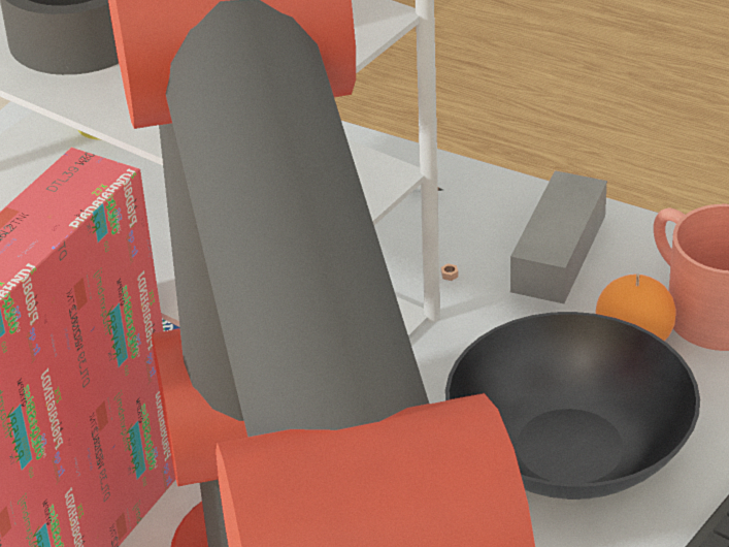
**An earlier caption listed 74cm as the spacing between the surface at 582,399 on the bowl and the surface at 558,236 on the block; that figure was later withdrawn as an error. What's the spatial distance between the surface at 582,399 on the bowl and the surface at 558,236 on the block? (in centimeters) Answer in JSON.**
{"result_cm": 15.9}

